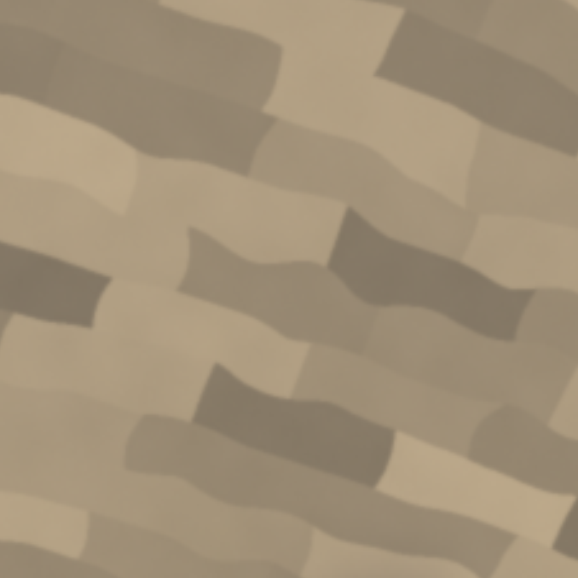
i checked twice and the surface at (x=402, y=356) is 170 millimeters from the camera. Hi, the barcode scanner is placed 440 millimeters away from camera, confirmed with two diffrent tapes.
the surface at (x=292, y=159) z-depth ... 164 millimeters.
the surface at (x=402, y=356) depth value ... 170 millimeters.
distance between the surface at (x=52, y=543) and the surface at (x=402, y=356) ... 82 millimeters.
